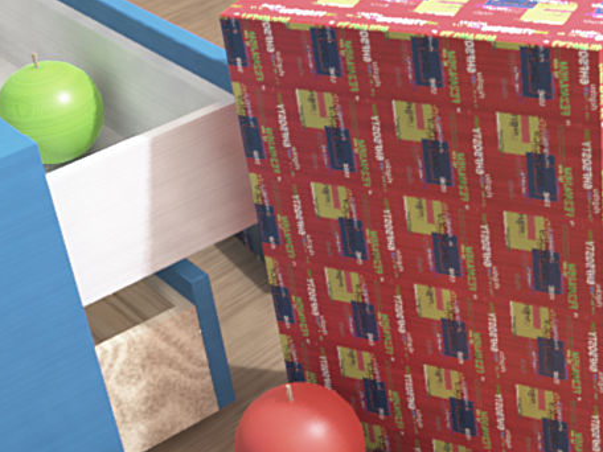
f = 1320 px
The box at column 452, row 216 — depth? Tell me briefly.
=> About 65.4 cm from the camera.
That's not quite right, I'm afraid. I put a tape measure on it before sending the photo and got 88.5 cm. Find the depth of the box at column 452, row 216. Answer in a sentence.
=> It's 88.5 cm away.
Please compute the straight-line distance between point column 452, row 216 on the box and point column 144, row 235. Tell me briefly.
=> Straight line: 24.1 cm.
